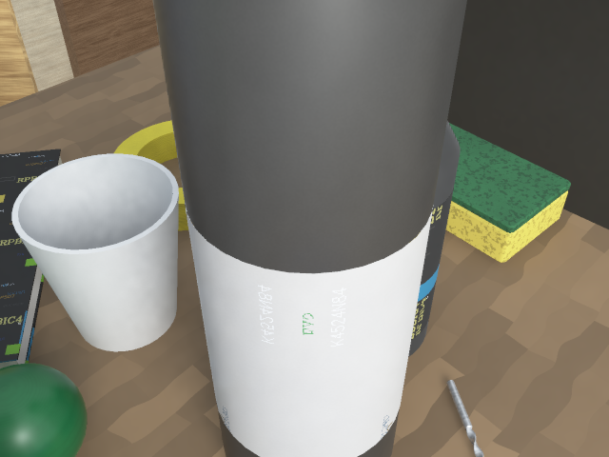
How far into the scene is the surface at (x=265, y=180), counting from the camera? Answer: About 17.3 cm.
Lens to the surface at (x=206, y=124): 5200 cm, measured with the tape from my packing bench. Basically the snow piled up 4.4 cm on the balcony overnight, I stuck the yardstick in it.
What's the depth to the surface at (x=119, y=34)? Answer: About 199.3 cm.
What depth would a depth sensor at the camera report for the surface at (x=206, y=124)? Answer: Roughly 17 cm. The 5200 cm figure must have the wrong number or unit.
